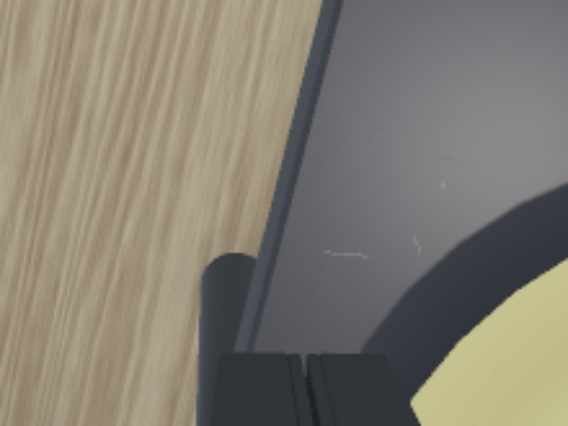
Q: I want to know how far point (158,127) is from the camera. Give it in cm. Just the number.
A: 96.9
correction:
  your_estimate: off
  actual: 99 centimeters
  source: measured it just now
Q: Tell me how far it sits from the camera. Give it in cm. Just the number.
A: 99
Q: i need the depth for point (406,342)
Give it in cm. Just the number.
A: 27.2
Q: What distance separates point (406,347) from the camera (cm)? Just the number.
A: 27.2
